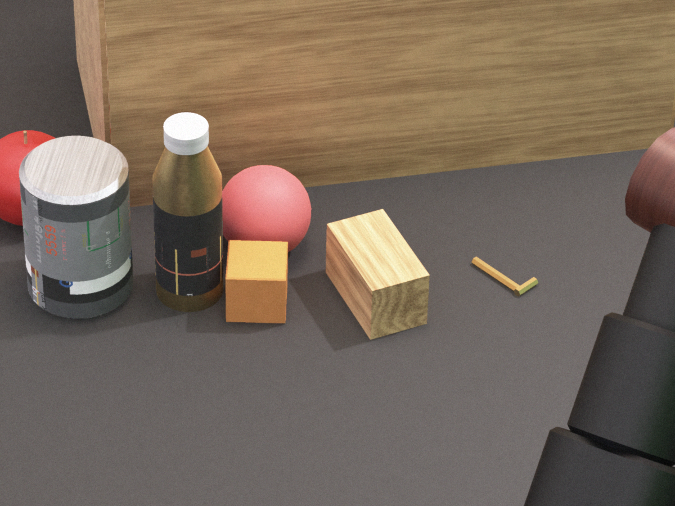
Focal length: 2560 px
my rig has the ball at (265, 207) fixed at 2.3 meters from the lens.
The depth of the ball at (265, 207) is 2.3 meters.
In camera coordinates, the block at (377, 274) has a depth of 2.3 meters.
